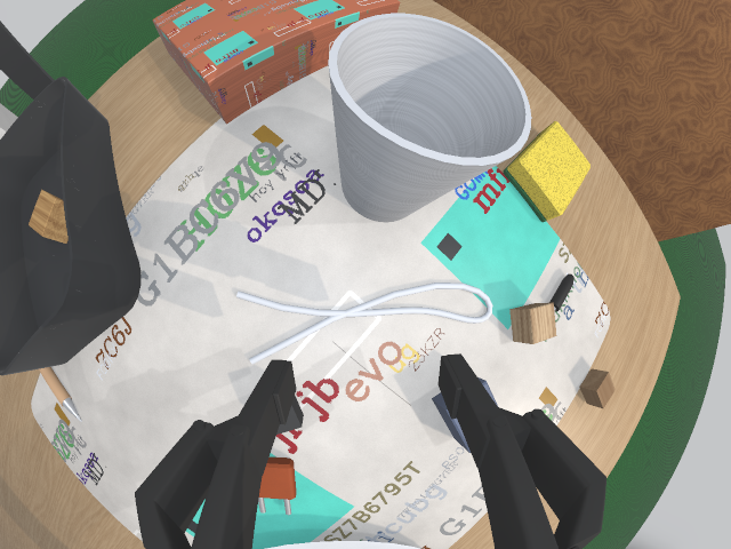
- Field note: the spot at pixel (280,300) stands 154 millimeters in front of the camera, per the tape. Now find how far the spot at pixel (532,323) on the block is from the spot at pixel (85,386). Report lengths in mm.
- 307 millimeters
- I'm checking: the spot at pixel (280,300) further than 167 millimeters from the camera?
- no
